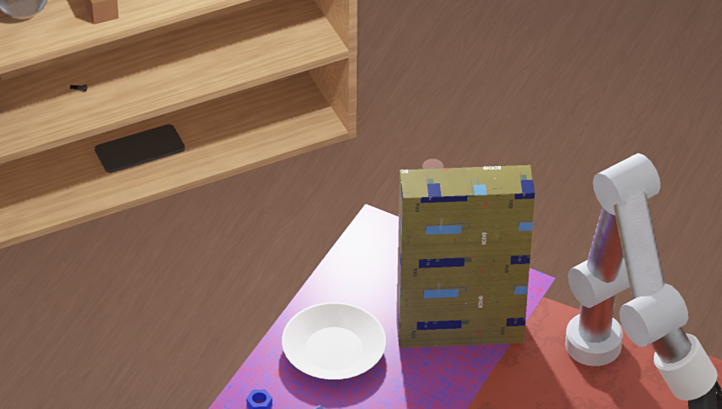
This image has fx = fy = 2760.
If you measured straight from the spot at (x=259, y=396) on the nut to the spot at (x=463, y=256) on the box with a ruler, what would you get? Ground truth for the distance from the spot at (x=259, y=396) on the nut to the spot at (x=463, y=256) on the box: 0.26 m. 0.26 m
